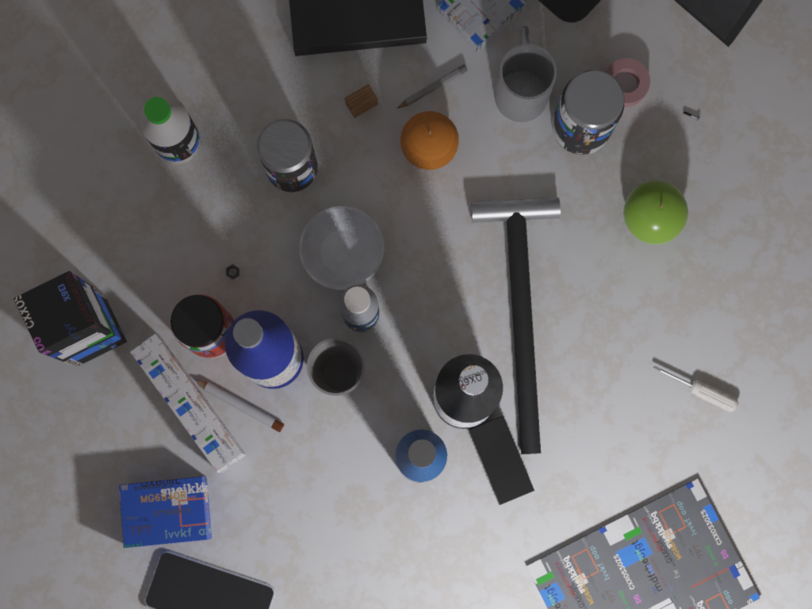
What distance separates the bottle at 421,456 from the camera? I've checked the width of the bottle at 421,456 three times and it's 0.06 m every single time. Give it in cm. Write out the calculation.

Physical size = 6.0 cm (from the question)
Edges: (396, 456), (446, 456)
Size in the image = 446 - 396 = 50 px
Focal length: about 1480 px
Depth = focal length * physical size / size in the image = 1480 * 6.0 / 50 = 177.6 cm
